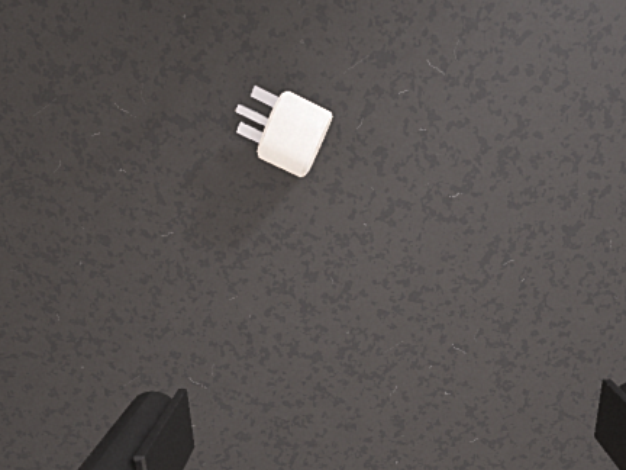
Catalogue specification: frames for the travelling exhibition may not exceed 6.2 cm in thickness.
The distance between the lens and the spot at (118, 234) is 30 cm.
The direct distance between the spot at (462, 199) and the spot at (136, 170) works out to 21 cm.
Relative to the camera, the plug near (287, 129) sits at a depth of 23 cm.
